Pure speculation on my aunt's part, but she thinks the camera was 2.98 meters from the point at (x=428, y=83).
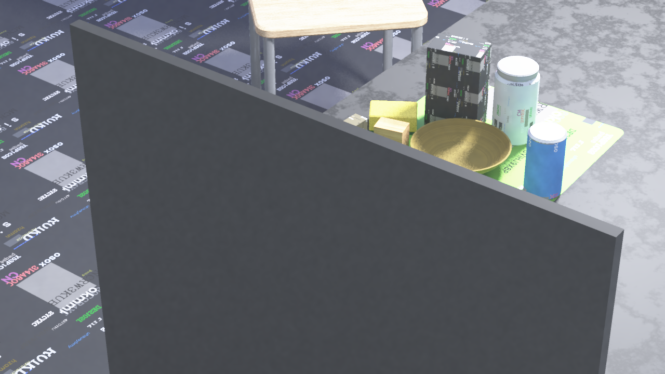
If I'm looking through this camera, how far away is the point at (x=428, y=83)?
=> approx. 2.65 meters
